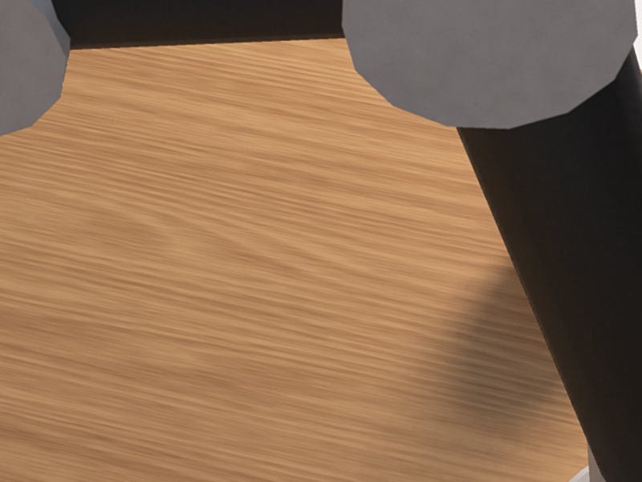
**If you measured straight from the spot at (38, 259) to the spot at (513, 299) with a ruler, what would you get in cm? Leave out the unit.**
28

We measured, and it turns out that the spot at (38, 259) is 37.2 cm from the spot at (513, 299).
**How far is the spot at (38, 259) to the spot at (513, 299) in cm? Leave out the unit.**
37.2

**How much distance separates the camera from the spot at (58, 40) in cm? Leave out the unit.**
66.1

